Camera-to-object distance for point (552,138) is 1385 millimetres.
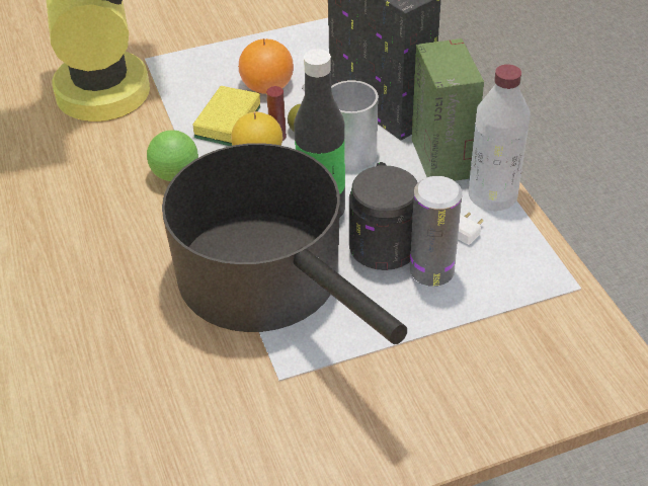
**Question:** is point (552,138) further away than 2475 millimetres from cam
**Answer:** no

